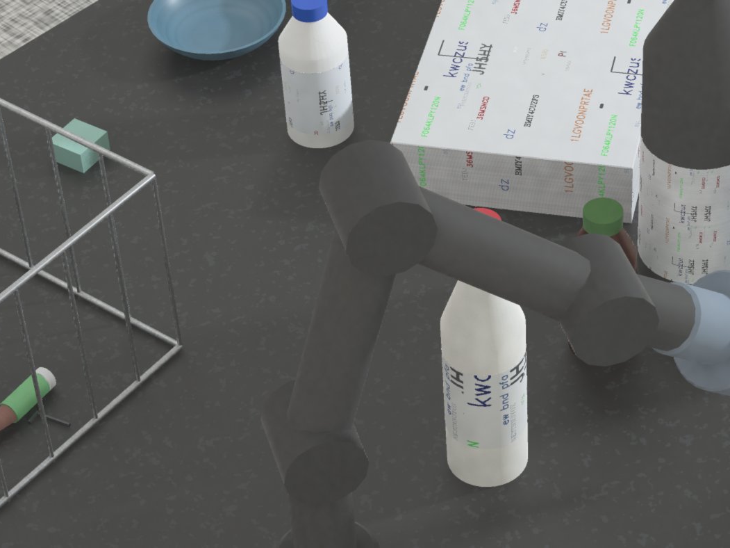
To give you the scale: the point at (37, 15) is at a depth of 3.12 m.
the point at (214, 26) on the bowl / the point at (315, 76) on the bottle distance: 0.19 m.
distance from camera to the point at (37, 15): 3.12 m.
